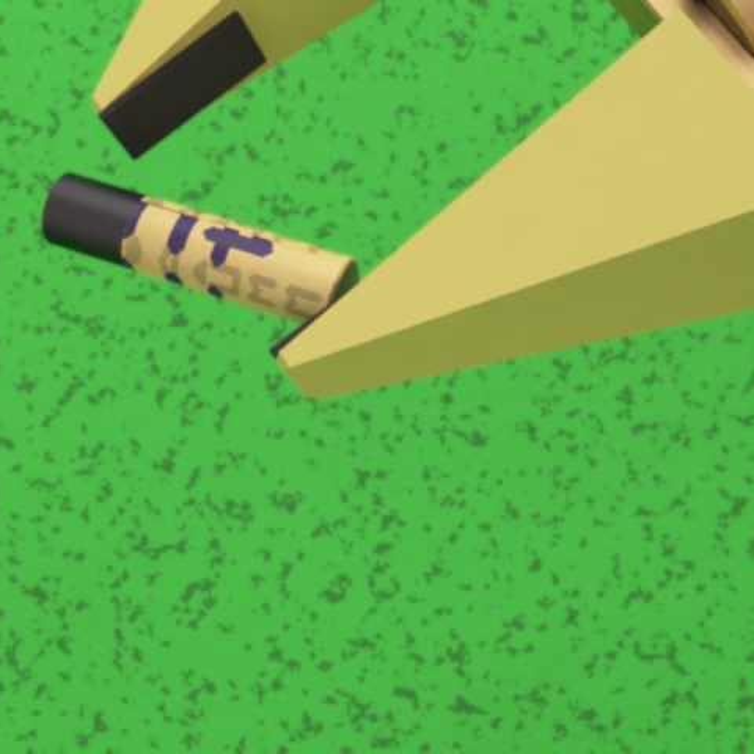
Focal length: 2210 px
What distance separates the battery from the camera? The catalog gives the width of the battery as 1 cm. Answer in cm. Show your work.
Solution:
Real span ≈ 1.0 cm (your figure)
Opposite edges: (188, 286), (210, 214)
Apparent span = √((210 - 188)² + (286 - 214)²) = 75 px
Distance from the camera = focal length · real span / apparent span = 2210 · 1.0 / 75 = 29.5 cm
